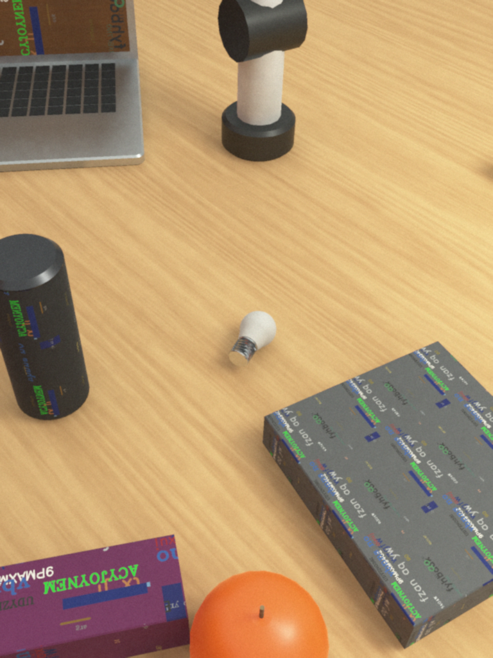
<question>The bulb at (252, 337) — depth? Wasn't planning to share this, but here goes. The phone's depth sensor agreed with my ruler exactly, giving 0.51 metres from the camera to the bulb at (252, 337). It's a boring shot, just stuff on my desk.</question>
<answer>0.51 metres</answer>
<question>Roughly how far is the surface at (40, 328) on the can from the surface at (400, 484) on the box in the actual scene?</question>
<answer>0.22 metres</answer>
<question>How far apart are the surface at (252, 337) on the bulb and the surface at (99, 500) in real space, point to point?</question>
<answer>0.15 metres</answer>
